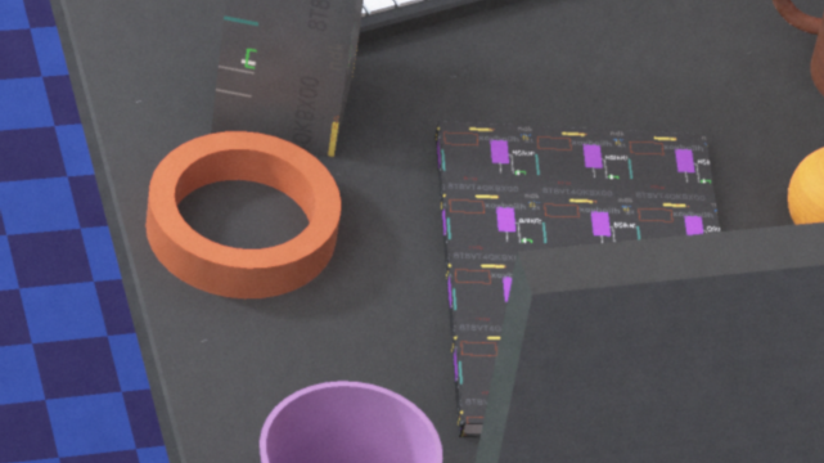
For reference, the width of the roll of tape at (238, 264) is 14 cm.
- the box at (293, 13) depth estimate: 284 cm
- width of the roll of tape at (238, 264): 14 cm
